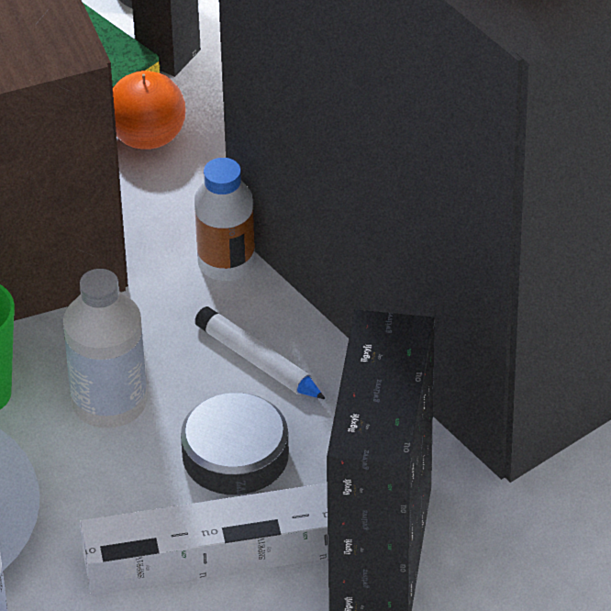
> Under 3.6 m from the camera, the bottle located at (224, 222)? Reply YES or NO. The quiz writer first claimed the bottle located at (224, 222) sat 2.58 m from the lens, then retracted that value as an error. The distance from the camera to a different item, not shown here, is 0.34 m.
YES.
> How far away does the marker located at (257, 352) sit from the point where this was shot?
2.8 m.
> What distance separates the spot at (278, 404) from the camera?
2.79 m.
